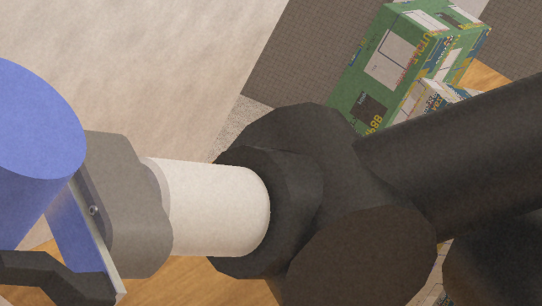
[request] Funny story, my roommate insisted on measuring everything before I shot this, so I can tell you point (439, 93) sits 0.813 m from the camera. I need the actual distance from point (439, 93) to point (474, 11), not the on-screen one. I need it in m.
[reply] ~2.485 m.
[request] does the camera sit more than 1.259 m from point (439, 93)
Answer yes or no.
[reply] No.
